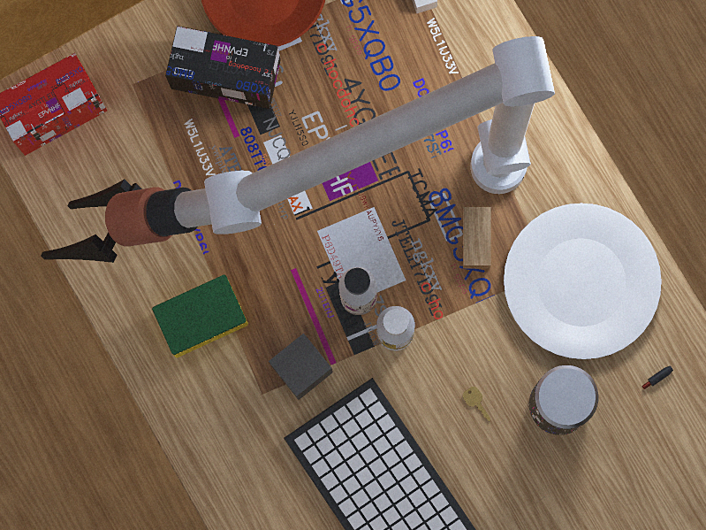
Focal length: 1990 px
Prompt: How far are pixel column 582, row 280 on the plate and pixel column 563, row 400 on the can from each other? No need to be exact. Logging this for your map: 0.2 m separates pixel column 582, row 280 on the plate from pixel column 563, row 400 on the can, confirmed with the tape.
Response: 0.2 m

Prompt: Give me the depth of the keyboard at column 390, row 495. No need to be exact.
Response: 2.5 m

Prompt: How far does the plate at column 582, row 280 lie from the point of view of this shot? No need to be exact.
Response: 2.5 m

